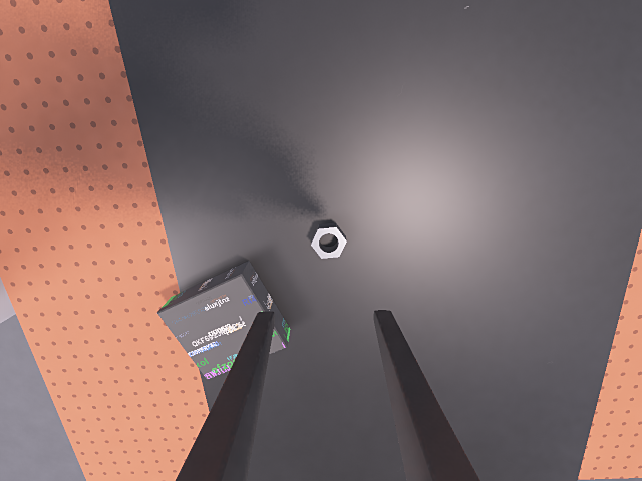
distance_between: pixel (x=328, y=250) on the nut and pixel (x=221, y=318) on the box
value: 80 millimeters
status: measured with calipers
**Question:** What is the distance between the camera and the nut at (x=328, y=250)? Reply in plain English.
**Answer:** It's 209 millimeters away.

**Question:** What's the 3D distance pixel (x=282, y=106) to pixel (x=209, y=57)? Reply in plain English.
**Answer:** I get 46 millimeters.

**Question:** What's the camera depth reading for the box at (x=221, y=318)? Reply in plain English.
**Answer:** 209 millimeters.

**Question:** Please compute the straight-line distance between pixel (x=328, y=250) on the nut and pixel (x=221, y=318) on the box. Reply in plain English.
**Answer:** Straight line: 80 millimeters.

